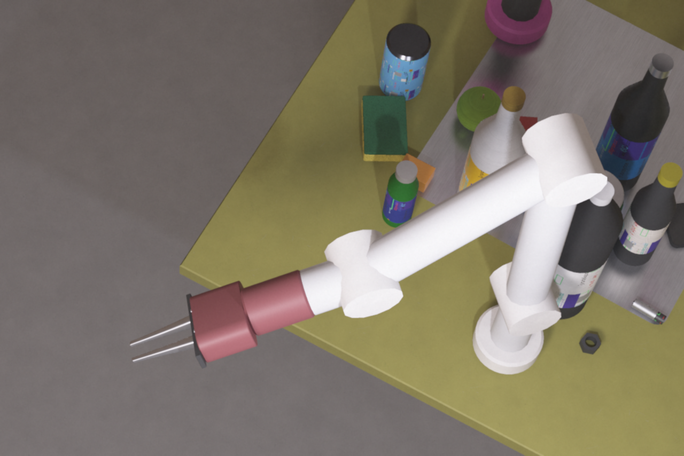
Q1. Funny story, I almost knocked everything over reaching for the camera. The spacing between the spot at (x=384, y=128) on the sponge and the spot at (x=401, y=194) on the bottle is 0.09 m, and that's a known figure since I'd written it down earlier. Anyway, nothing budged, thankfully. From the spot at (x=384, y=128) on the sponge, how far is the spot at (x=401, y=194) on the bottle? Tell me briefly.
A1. That's given as 0.09 m.

